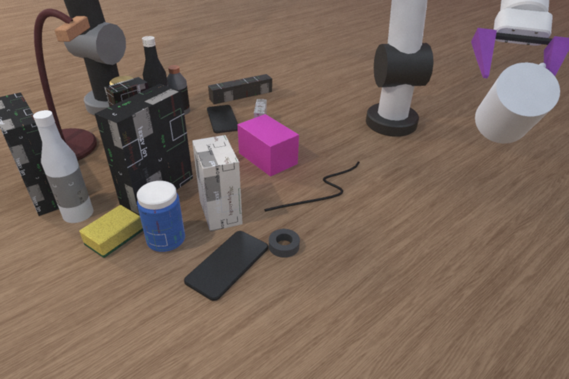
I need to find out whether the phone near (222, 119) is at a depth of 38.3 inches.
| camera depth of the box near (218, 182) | 31.8 inches |
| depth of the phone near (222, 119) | 48.1 inches |
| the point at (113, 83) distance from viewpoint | 44.5 inches |
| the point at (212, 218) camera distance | 33.7 inches |
